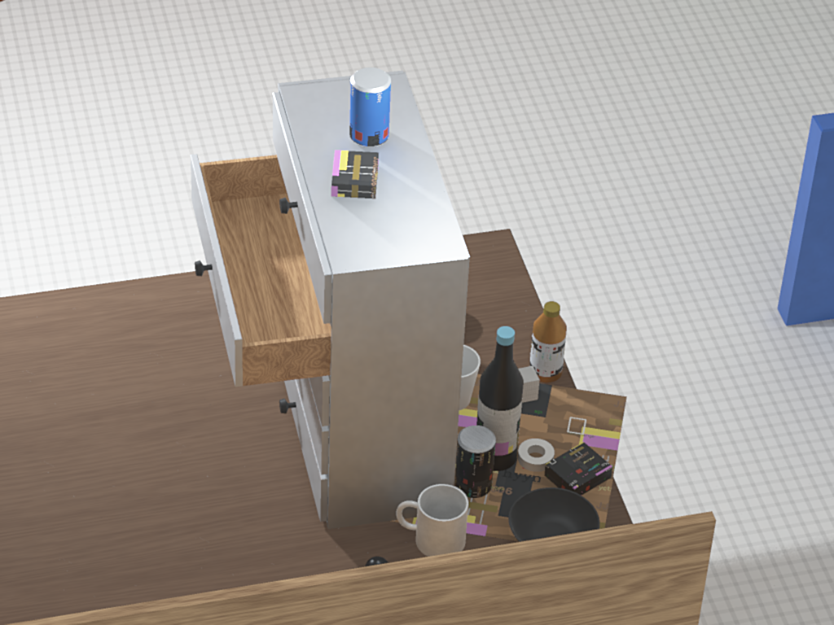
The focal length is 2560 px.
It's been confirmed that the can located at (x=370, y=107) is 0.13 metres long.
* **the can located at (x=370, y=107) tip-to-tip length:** 0.13 metres.
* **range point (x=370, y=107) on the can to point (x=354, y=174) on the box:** 0.12 metres.
